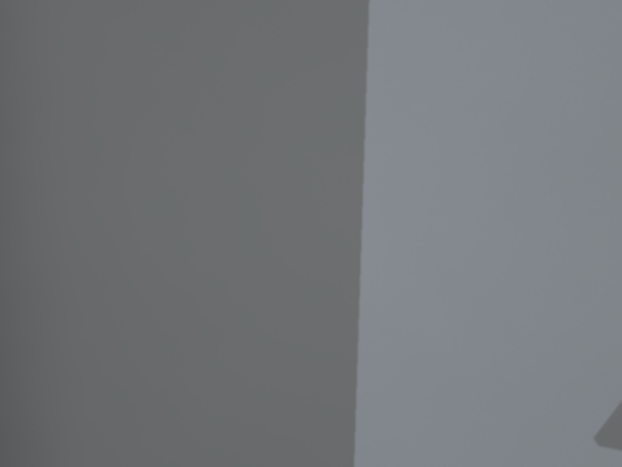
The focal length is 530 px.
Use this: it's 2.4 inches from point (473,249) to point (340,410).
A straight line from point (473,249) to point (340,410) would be 2.4 inches long.
